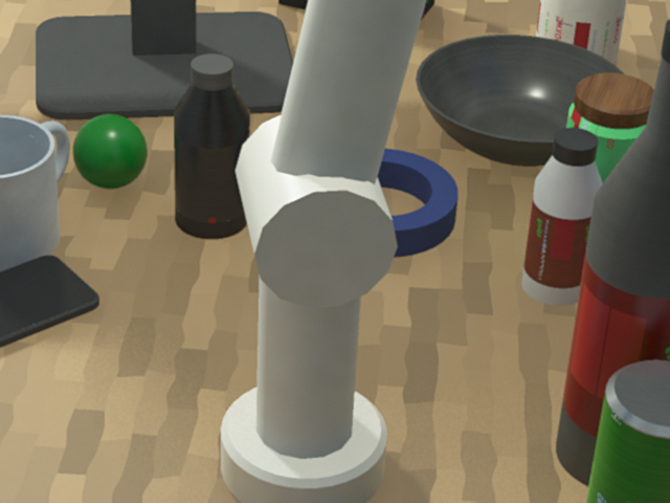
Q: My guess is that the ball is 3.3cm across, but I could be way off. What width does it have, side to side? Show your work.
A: Depth ≈ 127.1 cm
Opposite edges: (73, 151), (147, 151)
Apparent size = 147 - 73 = 74 px
Focal length ≈ 1690 px
True size = depth × apparent size / focal length = 127.1 × 74 / 1690 = 5.6 cm
